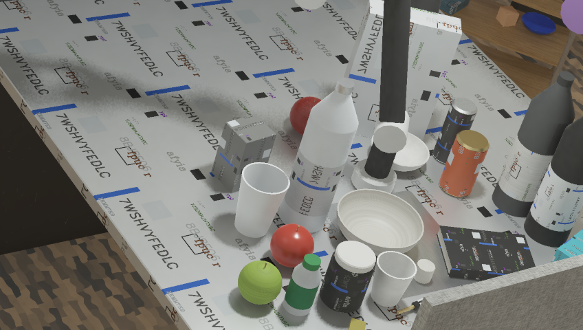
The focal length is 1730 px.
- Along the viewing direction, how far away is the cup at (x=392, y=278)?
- About 3.01 m.
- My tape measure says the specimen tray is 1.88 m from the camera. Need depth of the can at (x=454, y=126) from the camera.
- About 3.39 m.
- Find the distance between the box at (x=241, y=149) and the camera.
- About 3.15 m.
